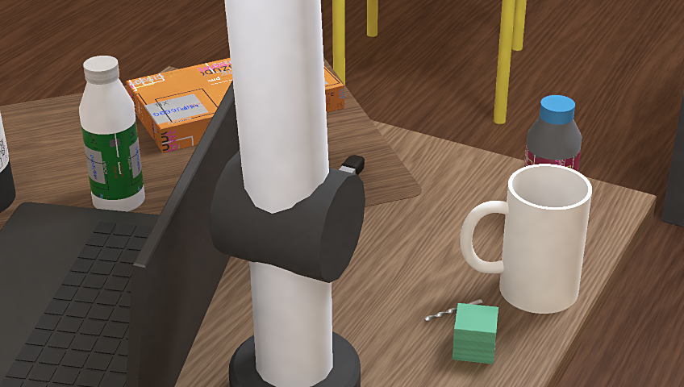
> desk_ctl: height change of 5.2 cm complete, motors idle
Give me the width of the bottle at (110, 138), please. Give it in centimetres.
4.8 cm
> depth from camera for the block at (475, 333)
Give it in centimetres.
90.5 cm
